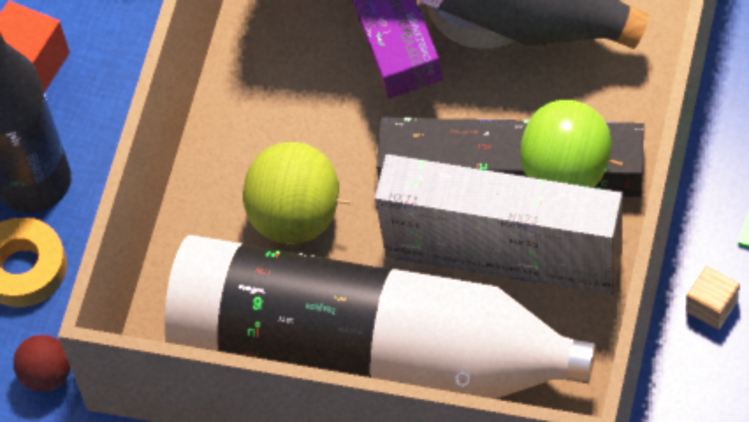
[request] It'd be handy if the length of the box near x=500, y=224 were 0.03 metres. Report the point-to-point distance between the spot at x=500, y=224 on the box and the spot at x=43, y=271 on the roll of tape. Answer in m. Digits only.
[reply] 0.36
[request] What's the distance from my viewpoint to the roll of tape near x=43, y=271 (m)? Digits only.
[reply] 2.05
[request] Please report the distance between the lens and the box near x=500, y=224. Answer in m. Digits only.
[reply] 1.98
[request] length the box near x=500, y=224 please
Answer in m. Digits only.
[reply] 0.18
